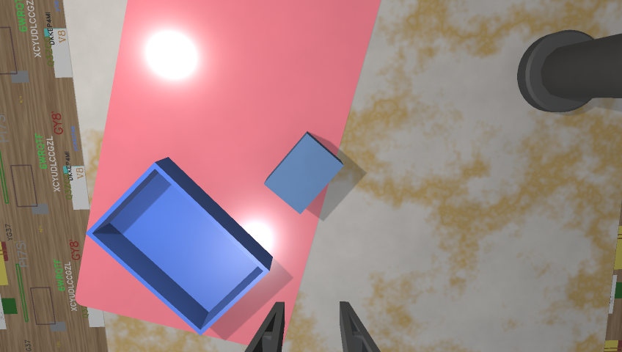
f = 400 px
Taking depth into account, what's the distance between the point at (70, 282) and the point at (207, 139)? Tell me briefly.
About 97.8 cm, straight-line.
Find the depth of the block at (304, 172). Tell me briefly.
Depth: 43.9 cm.
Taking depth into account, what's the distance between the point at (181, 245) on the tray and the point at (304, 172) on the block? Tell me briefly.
That's roughly 18.6 cm.
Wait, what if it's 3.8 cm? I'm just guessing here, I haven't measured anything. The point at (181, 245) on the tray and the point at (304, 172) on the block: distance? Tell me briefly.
About 18.6 cm.
